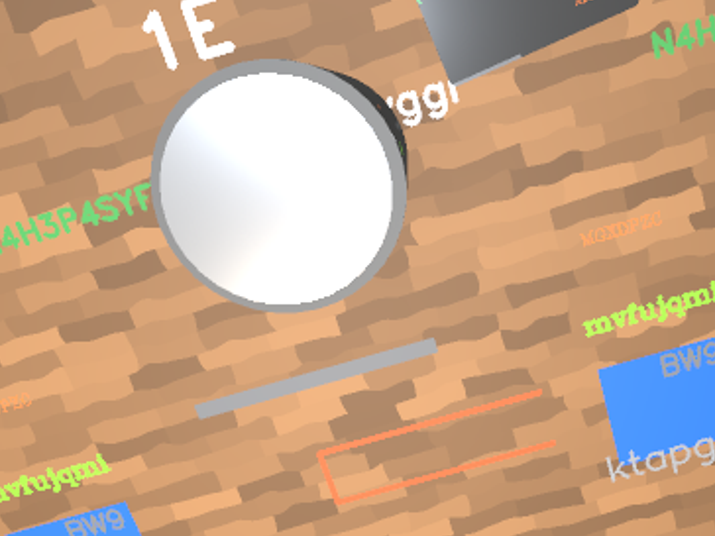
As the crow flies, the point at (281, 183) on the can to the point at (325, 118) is 22 millimeters.
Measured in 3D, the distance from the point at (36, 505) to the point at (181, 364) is 108 millimeters.
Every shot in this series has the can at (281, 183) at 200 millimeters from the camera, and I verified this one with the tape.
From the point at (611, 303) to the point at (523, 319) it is 42 millimeters.
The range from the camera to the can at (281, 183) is 200 millimeters.
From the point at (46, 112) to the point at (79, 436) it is 149 millimeters.
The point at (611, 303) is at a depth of 311 millimeters.
